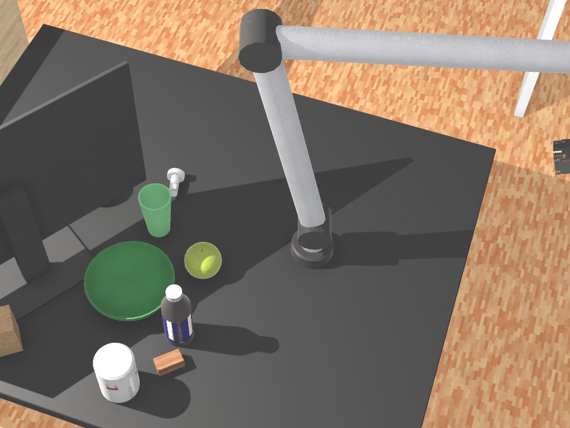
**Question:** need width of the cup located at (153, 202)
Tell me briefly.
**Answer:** Looks like 0.06 m.

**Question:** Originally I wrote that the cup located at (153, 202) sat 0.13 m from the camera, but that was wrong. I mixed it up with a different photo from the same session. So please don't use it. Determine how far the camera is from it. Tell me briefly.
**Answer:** The camera is 1.93 m from the cup located at (153, 202).

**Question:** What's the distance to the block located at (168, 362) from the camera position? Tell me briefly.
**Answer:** I'd estimate 1.76 m.

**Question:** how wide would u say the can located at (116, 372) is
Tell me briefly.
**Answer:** The can located at (116, 372): about 0.07 m.

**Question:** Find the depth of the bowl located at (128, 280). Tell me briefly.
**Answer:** I'd say 1.89 m.

